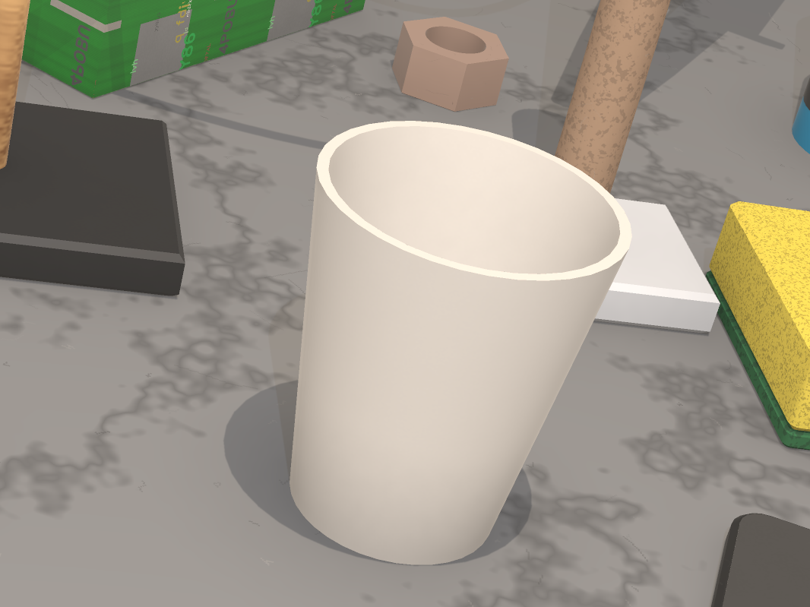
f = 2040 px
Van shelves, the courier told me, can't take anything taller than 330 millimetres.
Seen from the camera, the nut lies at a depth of 776 millimetres.
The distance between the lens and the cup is 484 millimetres.
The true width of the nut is 43 millimetres.
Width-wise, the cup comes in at 69 millimetres.
